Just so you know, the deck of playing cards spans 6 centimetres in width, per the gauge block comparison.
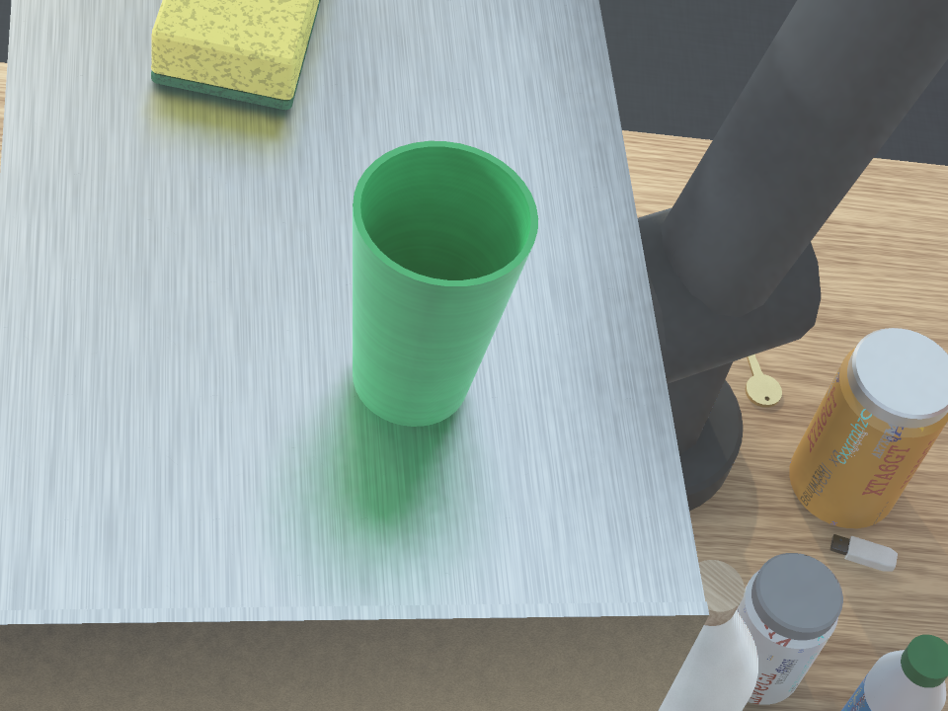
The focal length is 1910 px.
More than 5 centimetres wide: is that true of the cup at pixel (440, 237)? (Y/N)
Y.
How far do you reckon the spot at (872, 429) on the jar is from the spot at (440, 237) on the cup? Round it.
56 centimetres.
